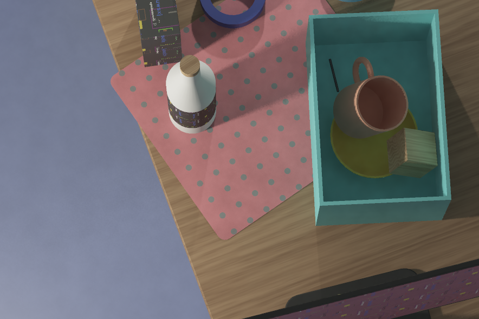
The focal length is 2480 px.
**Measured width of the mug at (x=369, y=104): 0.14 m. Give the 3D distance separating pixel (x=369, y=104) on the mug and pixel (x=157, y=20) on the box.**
0.49 m

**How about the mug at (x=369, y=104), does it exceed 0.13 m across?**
yes

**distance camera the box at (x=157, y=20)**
5.01 m

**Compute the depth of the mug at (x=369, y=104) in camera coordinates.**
5.14 m

